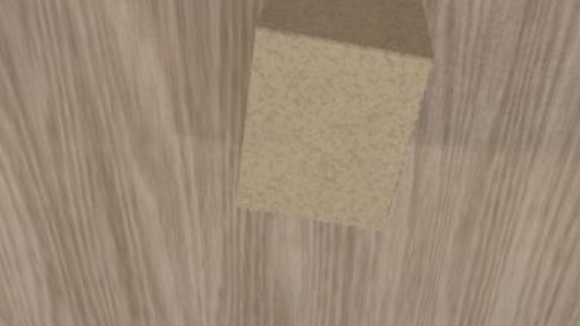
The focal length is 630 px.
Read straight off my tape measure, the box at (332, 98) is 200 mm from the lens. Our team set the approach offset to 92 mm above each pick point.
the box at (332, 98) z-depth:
200 mm
